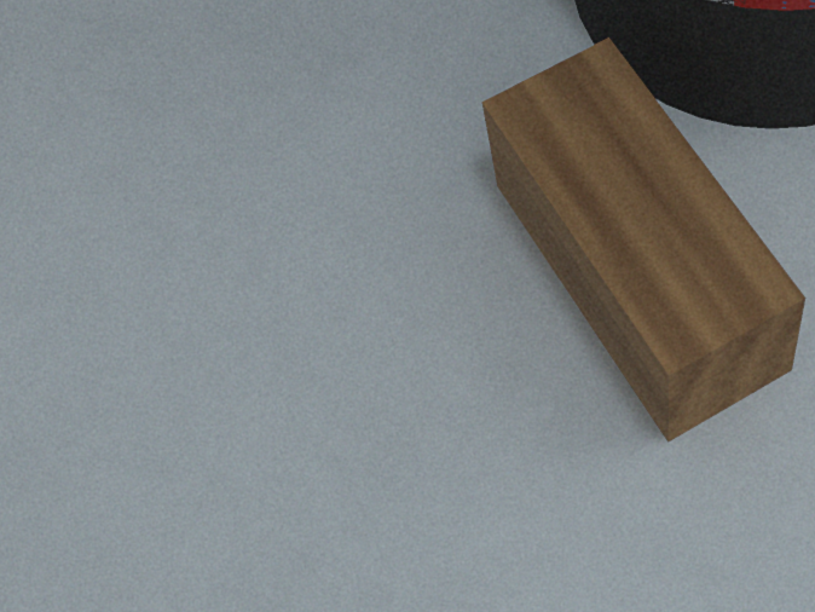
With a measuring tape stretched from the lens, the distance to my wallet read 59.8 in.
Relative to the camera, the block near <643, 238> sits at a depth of 10.5 in.
